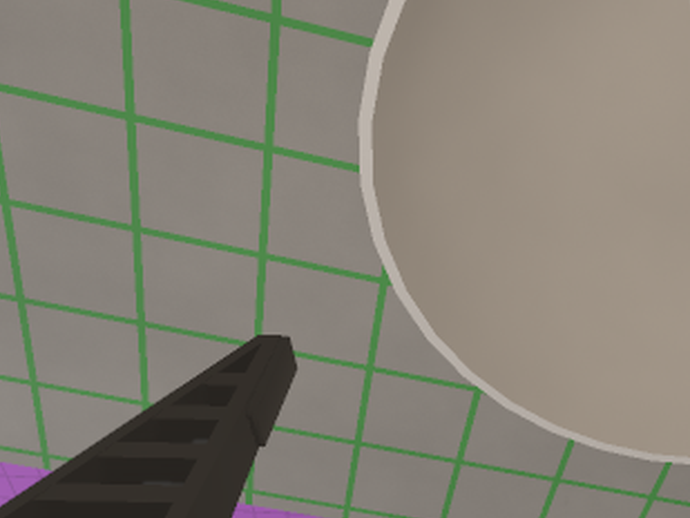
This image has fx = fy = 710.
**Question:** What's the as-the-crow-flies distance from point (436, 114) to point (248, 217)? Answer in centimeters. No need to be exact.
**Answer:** 9 centimetres.

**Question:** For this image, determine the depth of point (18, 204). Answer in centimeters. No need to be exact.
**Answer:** 27 centimetres.

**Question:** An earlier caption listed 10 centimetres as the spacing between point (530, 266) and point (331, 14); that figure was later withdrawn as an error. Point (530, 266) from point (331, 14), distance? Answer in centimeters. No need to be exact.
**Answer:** 9 centimetres.

